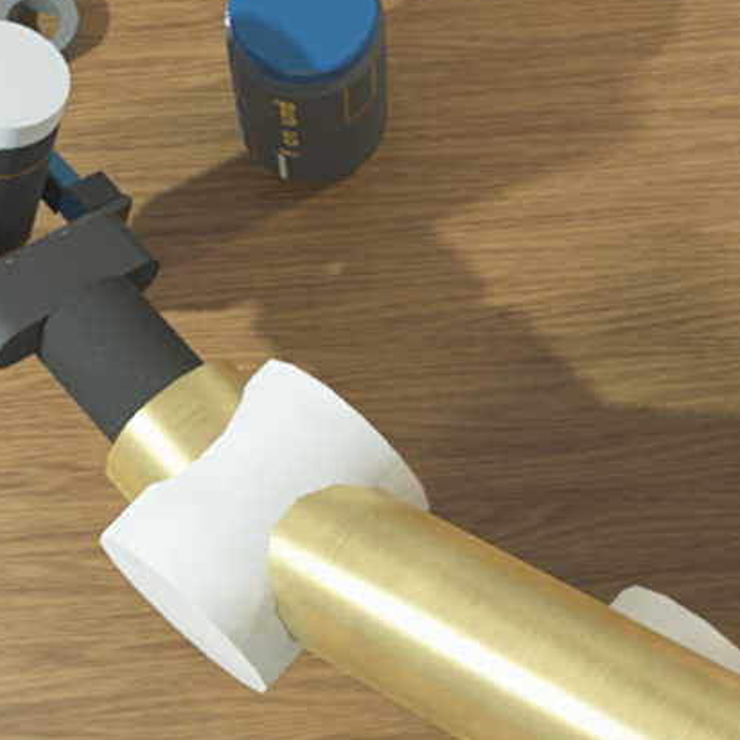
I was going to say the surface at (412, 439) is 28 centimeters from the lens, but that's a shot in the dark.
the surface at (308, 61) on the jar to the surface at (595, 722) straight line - 42 centimeters
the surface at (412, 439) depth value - 127 centimeters
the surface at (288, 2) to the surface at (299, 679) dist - 36 centimeters
